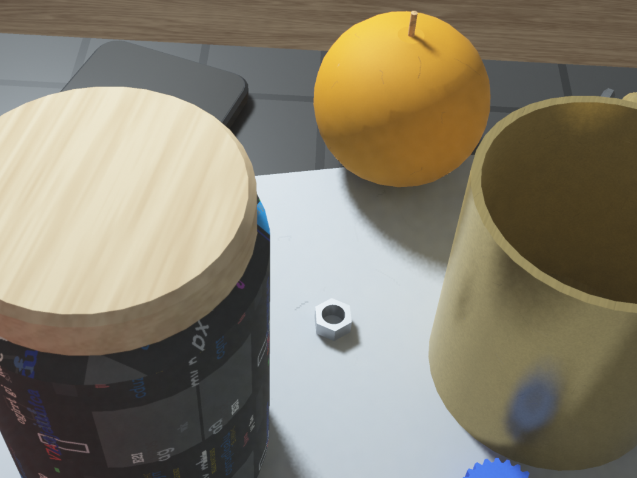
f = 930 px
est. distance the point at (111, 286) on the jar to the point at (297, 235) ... 7 inches
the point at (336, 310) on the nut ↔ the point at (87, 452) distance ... 5.3 inches
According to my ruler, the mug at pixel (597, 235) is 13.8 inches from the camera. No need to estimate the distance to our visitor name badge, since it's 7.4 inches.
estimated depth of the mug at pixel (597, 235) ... 13.8 inches
